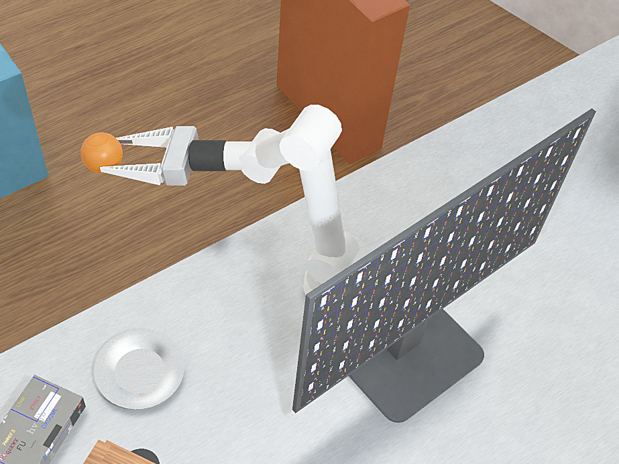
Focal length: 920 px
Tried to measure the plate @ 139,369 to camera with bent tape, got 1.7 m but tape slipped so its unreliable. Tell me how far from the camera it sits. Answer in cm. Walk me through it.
True size ~ 15.0 cm
Endpoints: (94, 369), (184, 369)
Size in the image = 184 - 94 = 90 px
Distance from the camera = focal length * true size / size in the image = 920 * 15.0 / 90 = 153.3 cm
